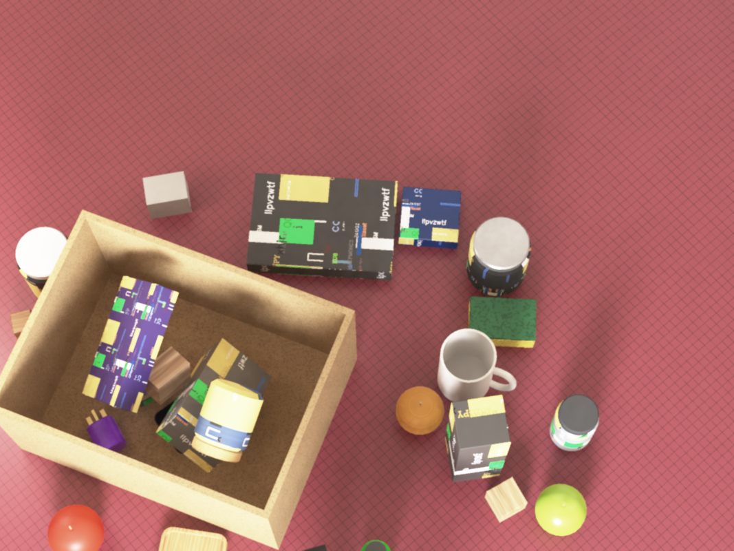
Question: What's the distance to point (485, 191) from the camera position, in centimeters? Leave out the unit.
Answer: 231

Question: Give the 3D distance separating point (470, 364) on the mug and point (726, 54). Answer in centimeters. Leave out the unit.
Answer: 66

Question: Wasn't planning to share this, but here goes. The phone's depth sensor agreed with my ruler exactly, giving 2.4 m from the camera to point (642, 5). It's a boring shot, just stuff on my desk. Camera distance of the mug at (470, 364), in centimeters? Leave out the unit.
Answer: 219

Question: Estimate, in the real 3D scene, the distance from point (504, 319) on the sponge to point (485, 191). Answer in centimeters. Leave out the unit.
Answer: 22

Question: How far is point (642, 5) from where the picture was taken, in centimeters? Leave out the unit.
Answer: 240

